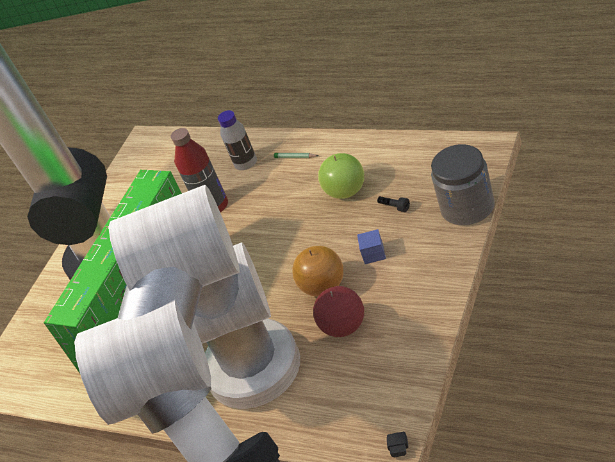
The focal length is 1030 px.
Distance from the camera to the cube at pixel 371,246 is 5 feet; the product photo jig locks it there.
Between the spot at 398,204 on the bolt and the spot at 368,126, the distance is 5 feet.
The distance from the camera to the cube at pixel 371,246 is 5 feet.
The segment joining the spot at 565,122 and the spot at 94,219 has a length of 6 feet.
